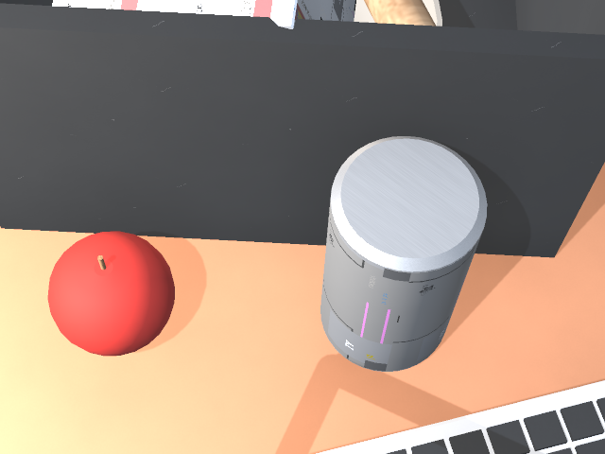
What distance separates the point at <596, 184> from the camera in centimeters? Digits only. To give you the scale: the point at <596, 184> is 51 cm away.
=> 51
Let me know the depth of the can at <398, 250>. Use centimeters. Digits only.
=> 36.7
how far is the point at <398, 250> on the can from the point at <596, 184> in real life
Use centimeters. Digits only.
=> 18.4
